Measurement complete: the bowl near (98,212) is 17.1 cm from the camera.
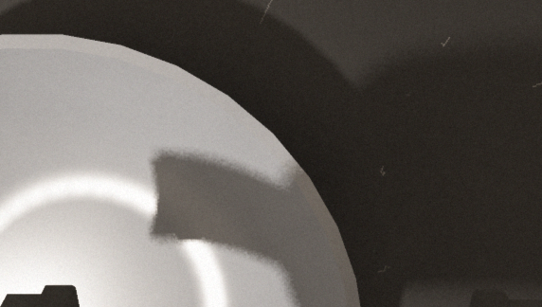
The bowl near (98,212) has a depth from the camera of 17.1 cm.
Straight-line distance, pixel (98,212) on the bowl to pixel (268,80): 5.9 cm.
